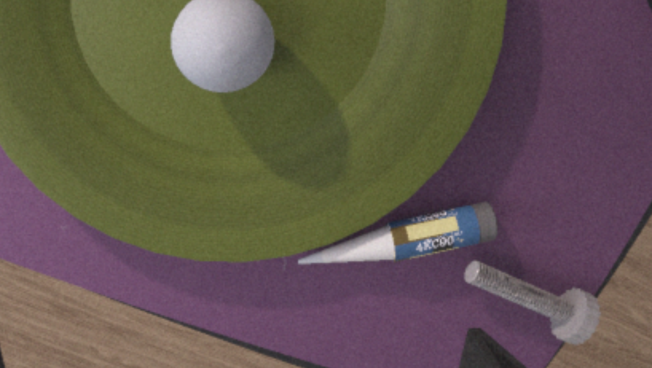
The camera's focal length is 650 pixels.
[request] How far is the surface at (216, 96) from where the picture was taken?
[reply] 27.2 cm
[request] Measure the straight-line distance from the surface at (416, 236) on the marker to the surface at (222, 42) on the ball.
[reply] 12.9 cm
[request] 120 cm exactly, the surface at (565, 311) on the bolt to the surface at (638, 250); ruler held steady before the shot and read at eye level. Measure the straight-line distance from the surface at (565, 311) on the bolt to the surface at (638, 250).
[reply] 120 cm
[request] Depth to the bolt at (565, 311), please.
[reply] 32.7 cm
